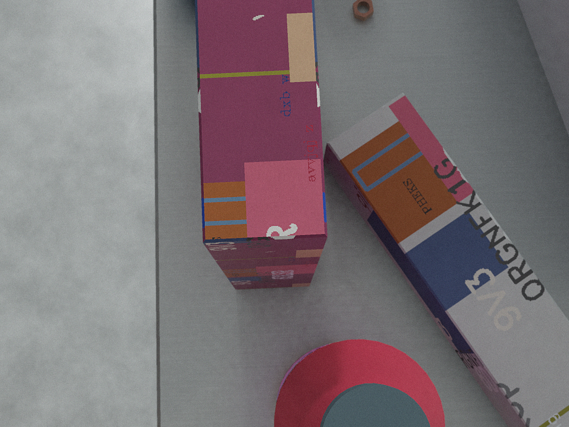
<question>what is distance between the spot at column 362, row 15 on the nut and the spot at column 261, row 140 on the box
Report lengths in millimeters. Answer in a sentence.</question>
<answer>Going straight from the spot at column 362, row 15 on the nut to the spot at column 261, row 140 on the box covers 207 millimetres.</answer>
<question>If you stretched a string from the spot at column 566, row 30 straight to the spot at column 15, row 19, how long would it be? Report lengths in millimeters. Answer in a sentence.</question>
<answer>Measured in 3D, the distance from the spot at column 566, row 30 to the spot at column 15, row 19 is 992 millimetres.</answer>
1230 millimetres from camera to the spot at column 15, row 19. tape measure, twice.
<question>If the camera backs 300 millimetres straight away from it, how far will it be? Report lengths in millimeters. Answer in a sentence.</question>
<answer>That would be 1530 millimetres.</answer>
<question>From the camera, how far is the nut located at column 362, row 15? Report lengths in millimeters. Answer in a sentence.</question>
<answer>The camera sees the nut located at column 362, row 15 at a depth of 438 millimetres.</answer>
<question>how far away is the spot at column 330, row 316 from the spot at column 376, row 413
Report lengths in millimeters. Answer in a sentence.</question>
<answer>A string stretched from the spot at column 376, row 413 to the spot at column 330, row 316 would measure 182 millimetres.</answer>
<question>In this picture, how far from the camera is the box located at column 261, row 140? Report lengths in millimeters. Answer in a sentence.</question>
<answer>Along the camera's viewing axis, the box located at column 261, row 140 is 252 millimetres out.</answer>
